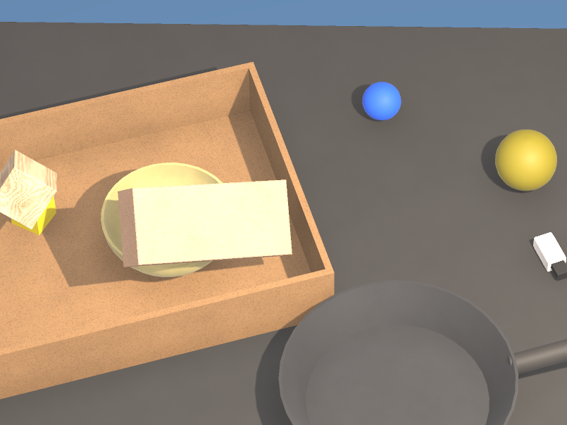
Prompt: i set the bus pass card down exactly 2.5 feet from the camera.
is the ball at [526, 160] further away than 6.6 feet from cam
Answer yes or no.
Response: Yes.

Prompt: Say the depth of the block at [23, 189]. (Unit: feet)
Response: 8.1 feet.

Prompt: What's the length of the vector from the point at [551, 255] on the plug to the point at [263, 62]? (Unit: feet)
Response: 1.4 feet.

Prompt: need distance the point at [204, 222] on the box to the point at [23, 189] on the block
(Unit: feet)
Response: 0.6 feet.

